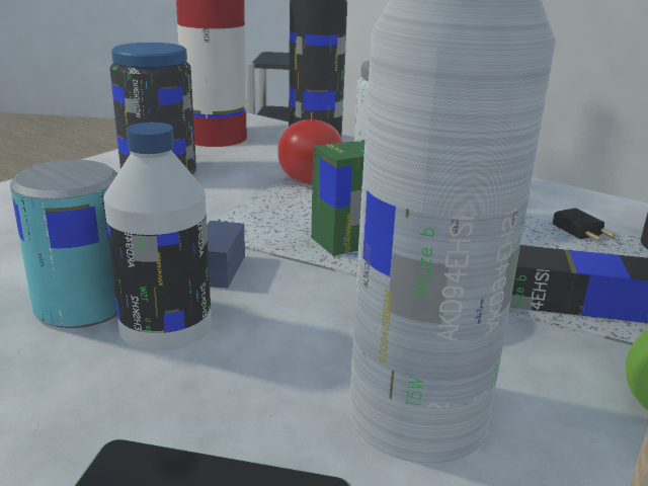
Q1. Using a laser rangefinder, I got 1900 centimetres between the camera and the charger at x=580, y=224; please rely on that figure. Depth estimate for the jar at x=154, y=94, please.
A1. ~72.6 centimetres

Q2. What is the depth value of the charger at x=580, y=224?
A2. 1900 centimetres can't be right. It looks like about 66.6 centimetres.

